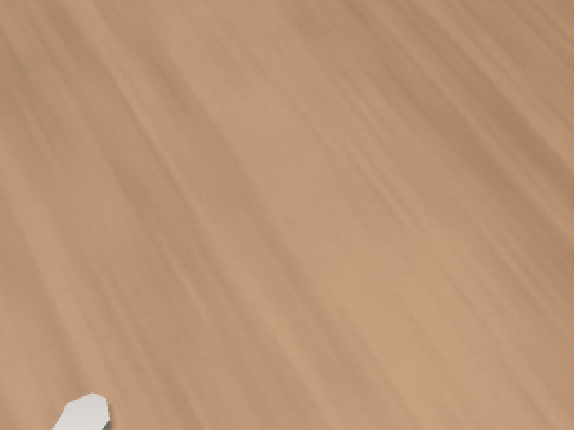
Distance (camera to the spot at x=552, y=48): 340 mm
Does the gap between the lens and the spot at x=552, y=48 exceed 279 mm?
Yes.
